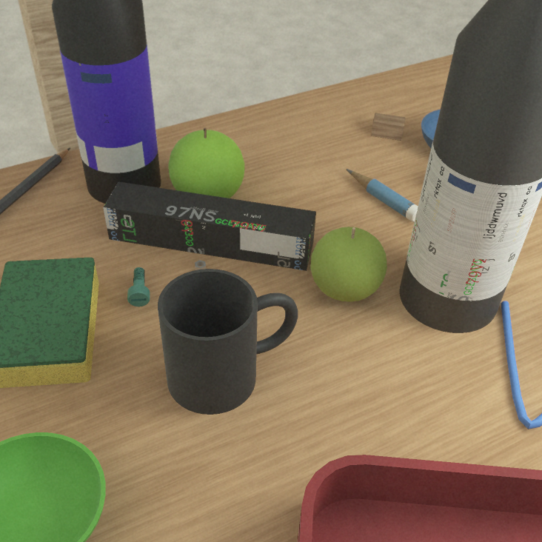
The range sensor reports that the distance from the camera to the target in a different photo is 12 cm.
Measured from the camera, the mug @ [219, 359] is 48.5 cm away.
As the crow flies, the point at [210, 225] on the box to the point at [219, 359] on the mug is 18.1 cm.
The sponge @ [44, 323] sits 54.9 cm from the camera.
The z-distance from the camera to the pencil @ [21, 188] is 71 cm.
